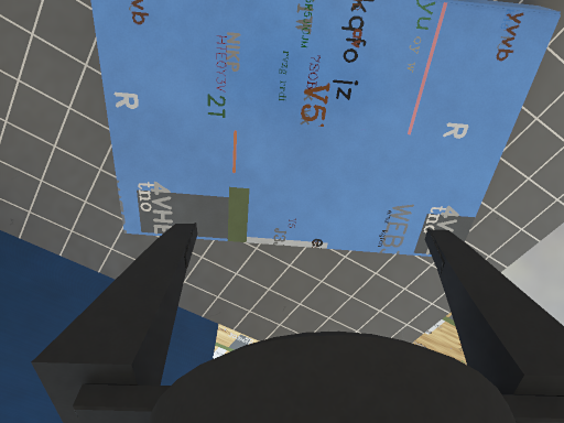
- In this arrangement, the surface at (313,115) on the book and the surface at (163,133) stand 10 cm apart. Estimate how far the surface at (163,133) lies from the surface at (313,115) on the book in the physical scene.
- 10 cm
